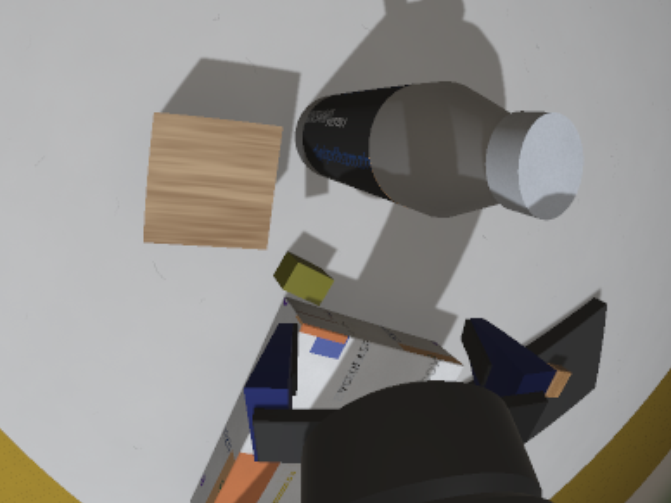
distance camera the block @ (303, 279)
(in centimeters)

24.3cm

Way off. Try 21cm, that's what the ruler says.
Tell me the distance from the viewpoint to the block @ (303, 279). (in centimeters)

21cm

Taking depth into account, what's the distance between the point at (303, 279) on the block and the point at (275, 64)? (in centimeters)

10.8cm

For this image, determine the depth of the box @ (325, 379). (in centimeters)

21.5cm

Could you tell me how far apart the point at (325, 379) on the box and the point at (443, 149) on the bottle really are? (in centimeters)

14.7cm

